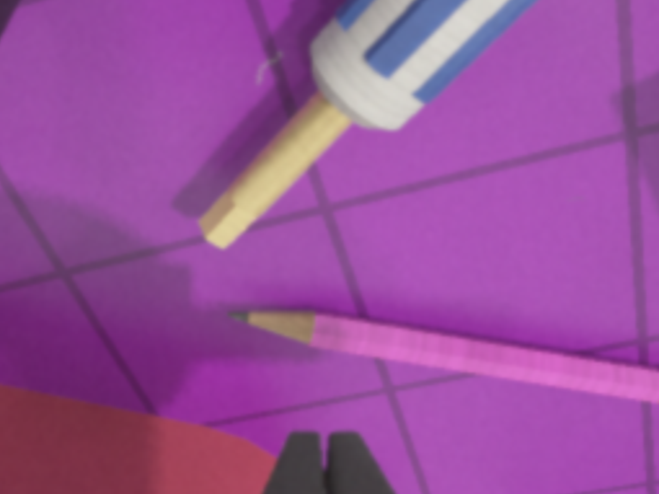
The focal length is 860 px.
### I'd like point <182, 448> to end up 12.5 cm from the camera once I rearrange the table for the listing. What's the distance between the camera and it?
20.6 cm

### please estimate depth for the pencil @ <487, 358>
19.1 cm

